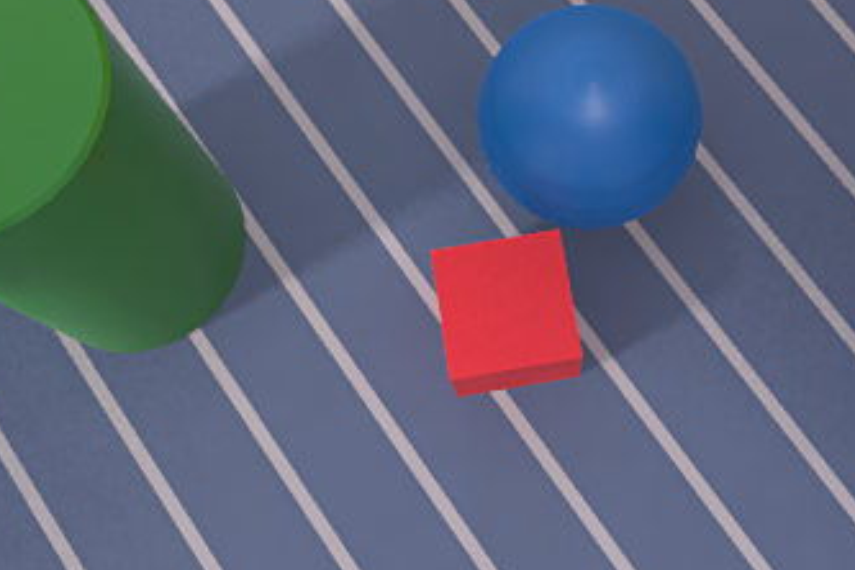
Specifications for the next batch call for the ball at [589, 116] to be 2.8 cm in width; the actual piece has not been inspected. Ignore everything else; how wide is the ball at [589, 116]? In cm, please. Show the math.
Depth ≈ 22.0 cm
Opposite edges: (478, 118), (699, 118)
Size in pixels = 699 - 478 = 221 px
Focal length ≈ 1300 px
Actual size = depth * size in pixels / focal length = 22.0 * 221 / 1300 = 3.7 cm
